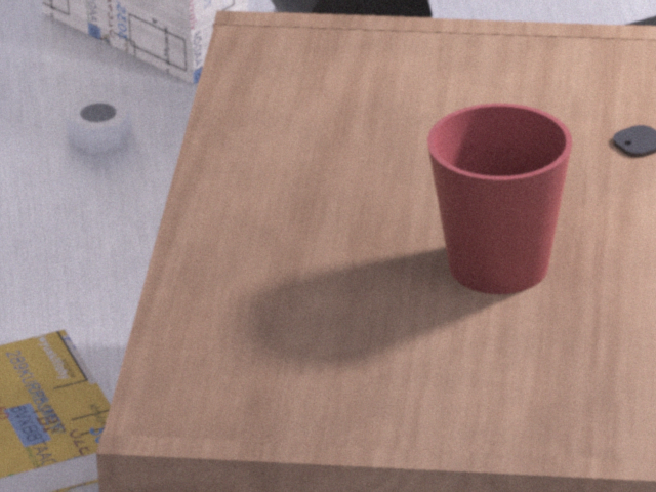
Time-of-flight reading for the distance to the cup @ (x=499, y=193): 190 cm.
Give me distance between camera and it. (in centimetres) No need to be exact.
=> 190 cm
